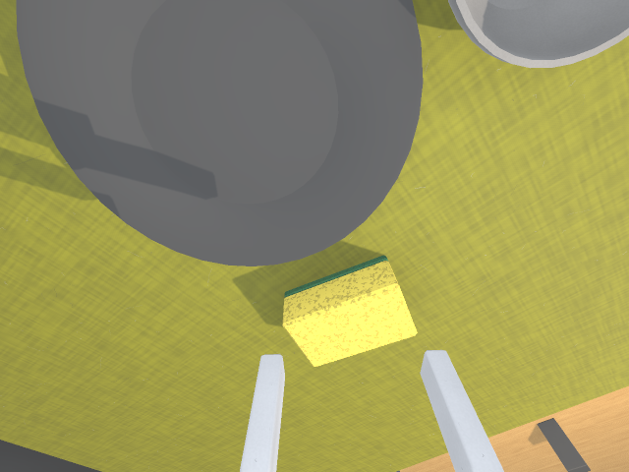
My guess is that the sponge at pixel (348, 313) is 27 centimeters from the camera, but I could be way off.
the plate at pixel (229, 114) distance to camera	17 centimeters
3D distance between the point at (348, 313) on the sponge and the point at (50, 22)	22 centimeters
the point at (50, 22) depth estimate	13 centimeters
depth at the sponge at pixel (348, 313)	21 centimeters
